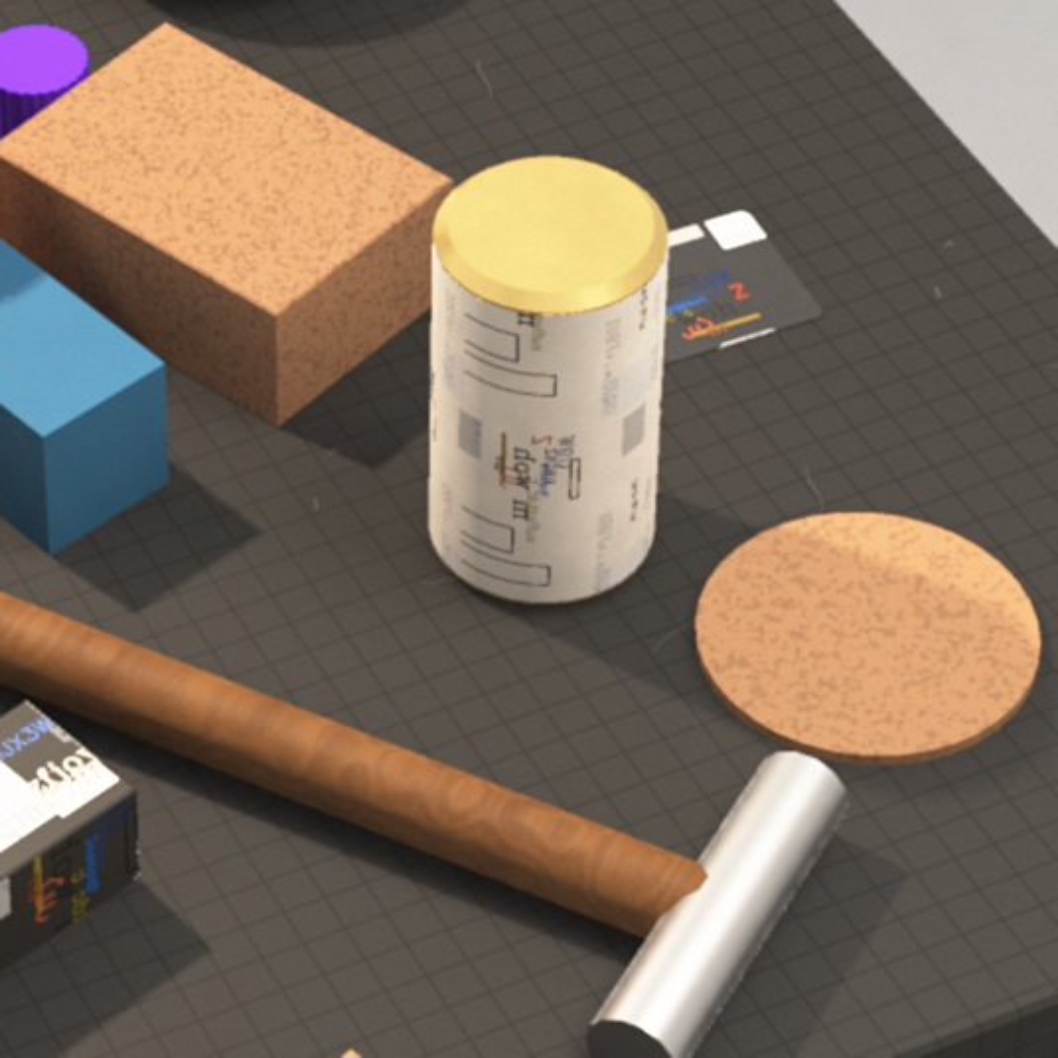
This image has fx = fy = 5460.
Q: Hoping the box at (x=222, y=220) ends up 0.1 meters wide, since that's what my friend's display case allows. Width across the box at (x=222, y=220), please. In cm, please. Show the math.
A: Depth ≈ 168.6 cm
Edge pixels: (141, 343), (289, 92)
Size in pixels = √((289 - 141)² + (343 - 92)²) = 291 px
True size = depth · size in pixels / focal length = 168.6 · 291 / 5460 = 9.0 cm
